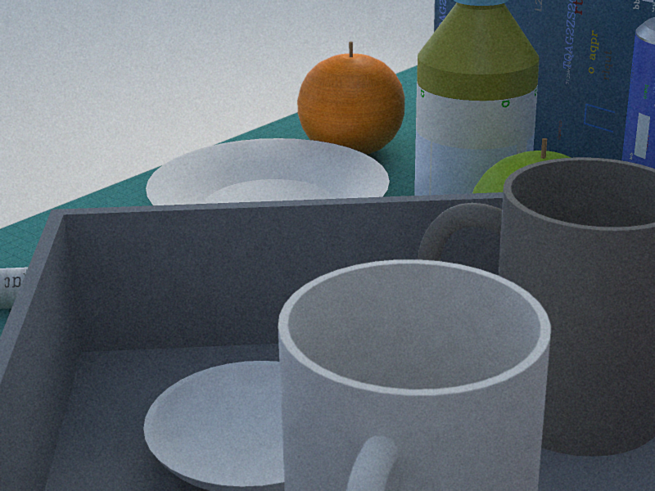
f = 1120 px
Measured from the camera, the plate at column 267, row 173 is 0.723 m away.
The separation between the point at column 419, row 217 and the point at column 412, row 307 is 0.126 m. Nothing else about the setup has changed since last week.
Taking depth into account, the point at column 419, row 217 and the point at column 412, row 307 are 0.126 m apart.
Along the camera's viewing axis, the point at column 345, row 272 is 0.378 m out.
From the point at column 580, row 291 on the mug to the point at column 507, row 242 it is 0.037 m.
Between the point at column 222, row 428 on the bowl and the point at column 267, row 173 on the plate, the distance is 0.283 m.
